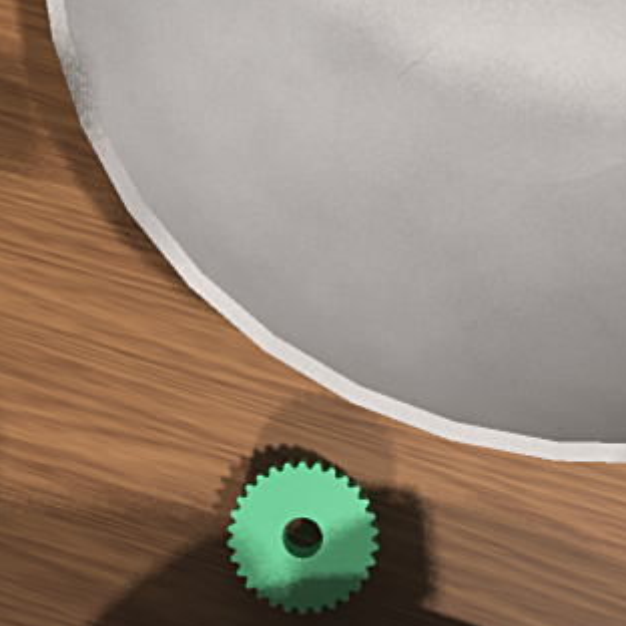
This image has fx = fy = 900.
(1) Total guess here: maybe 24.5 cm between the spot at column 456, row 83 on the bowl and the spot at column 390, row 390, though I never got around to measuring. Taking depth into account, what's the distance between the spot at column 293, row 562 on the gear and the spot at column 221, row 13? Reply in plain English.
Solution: roughly 11.9 cm
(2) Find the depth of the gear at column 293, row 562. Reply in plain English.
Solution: 19.1 cm from the camera.
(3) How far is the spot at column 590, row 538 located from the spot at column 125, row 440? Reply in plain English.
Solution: They're about 10.6 cm apart.
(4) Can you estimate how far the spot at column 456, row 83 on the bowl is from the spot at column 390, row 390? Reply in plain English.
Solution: It comes to 8.6 cm.
